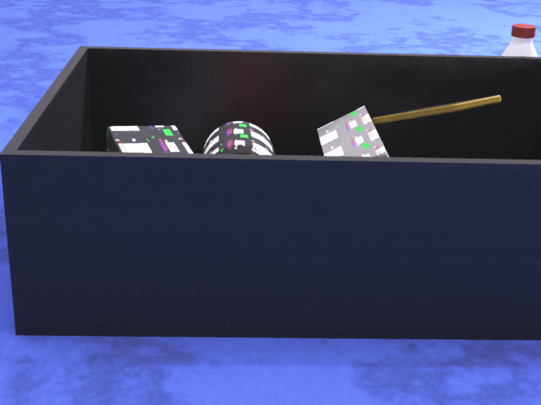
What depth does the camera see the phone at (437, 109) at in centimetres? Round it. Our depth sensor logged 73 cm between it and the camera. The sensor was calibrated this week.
73
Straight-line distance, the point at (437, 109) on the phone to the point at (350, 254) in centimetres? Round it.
20
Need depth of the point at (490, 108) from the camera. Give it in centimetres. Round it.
87
